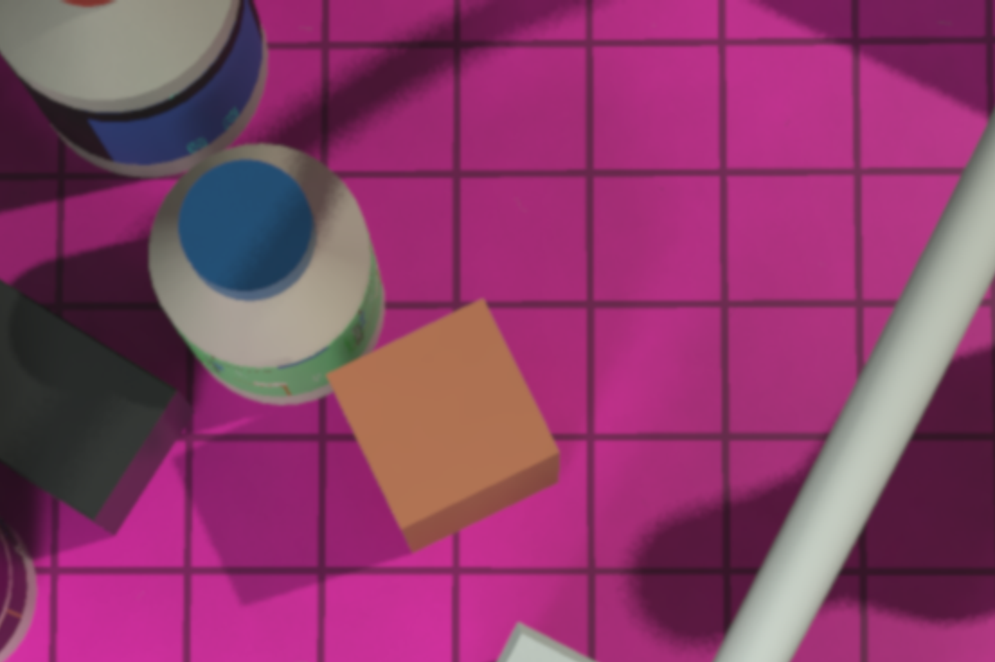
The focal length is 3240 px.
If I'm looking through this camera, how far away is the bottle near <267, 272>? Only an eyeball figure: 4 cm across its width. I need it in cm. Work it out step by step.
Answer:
Physical size ≈ 5.0 cm
Endpoints: (182, 332), (360, 214)
Size in pixels = √((360 − 182)² + (332 − 214)²) = 214 px
Depth = focal length × physical size ÷ size in pixels = 3240 × 5.0 ÷ 214 = 75.7 cm
